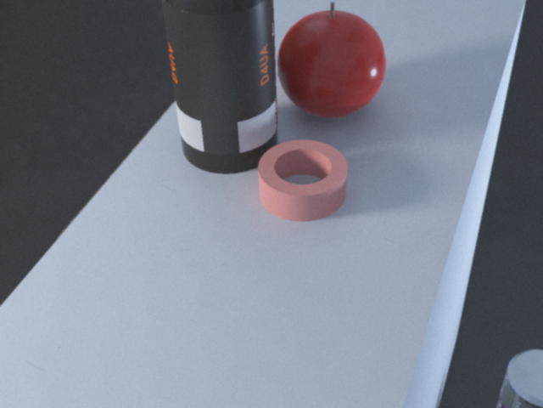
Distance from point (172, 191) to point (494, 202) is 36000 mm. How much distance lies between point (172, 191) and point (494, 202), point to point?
I think there's been a mix-up: it looks like 737 mm, not 36000 mm.
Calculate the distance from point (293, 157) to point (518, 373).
396 mm
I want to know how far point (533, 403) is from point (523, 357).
The distance is about 49 mm.
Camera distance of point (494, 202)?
Roughly 1074 mm from the viewpoint.
